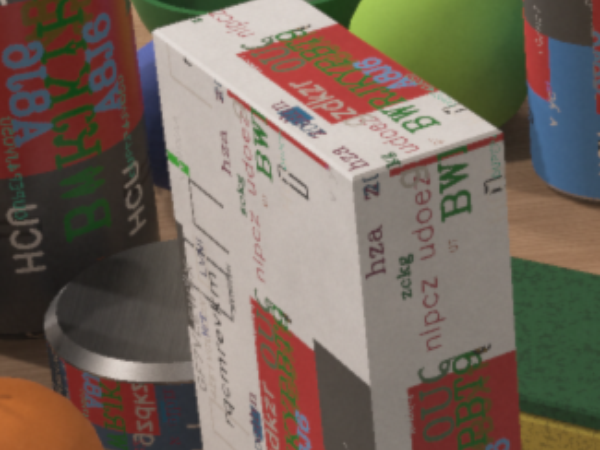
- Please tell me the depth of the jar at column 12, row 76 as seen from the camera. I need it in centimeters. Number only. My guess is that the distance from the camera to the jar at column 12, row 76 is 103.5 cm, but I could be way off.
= 86.6
